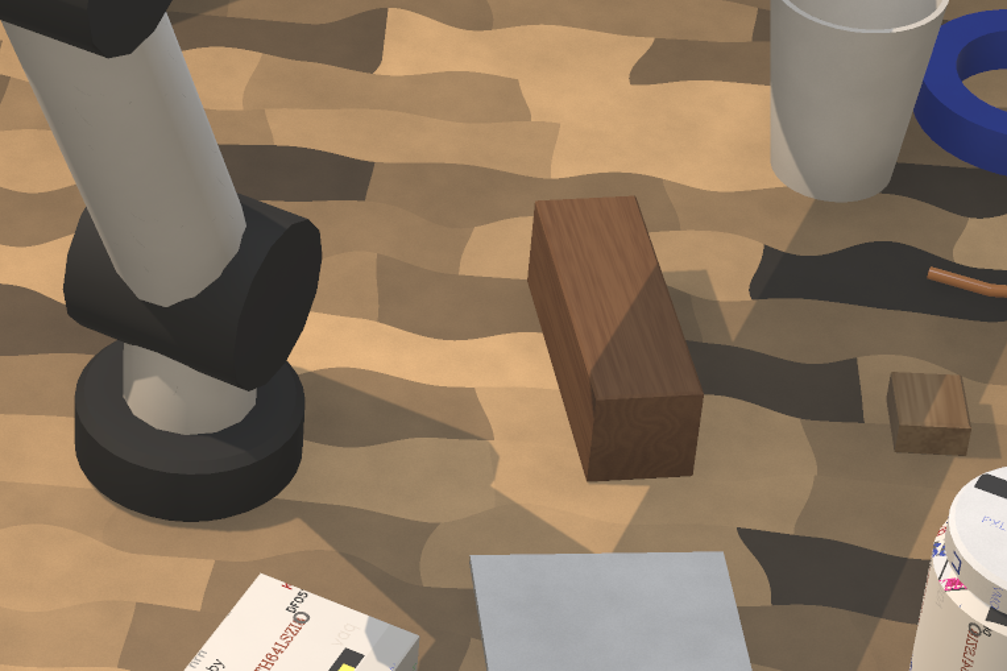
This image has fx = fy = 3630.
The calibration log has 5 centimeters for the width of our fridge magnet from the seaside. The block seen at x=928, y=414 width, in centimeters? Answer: The block seen at x=928, y=414 measures 3 centimeters across.
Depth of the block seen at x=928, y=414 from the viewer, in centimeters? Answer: The range from the camera to the block seen at x=928, y=414 is 160 centimeters.
